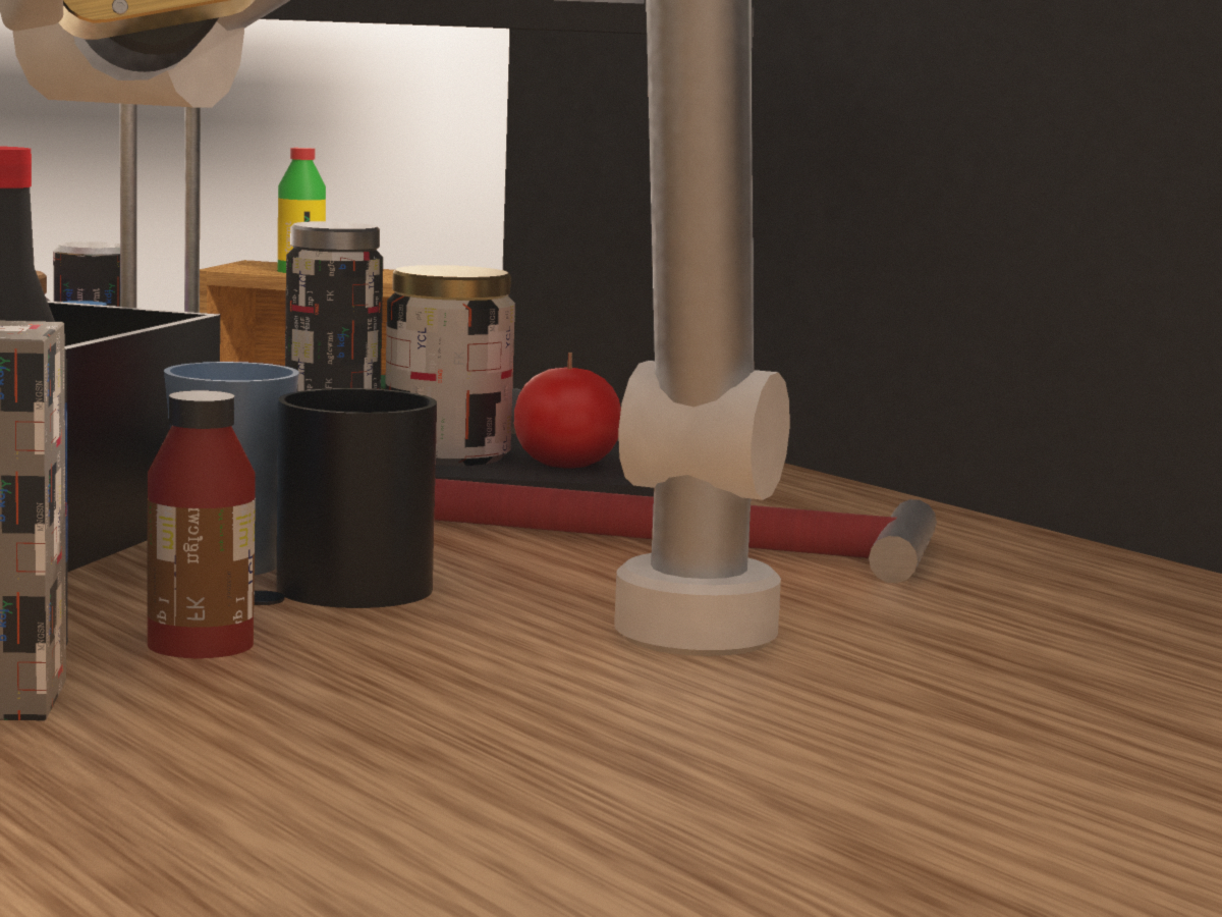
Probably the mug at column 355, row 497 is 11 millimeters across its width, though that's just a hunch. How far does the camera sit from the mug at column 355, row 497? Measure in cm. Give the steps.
Actual span ≈ 8.0 cm
Endpoints: (277, 497), (433, 499)
Span in the image = √((433 - 277)² + (499 - 497)²) = 156 px
Focal length ≈ 2270 px
Distance = focal length · actual span / span in the image = 2270 · 8.0 / 156 = 116.4 cm
